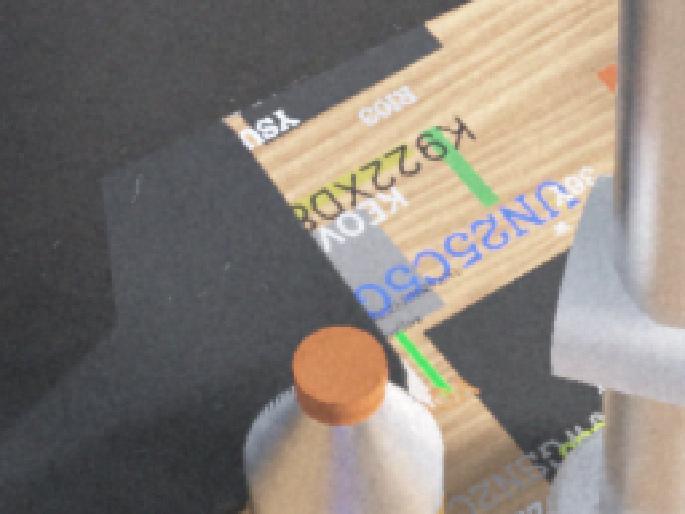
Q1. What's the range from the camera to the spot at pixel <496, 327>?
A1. Approx. 1.63 meters

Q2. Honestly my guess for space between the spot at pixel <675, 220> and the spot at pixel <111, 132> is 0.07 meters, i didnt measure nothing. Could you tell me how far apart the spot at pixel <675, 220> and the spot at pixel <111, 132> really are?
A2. Approx. 0.25 meters

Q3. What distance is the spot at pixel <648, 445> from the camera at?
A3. Approx. 1.46 meters

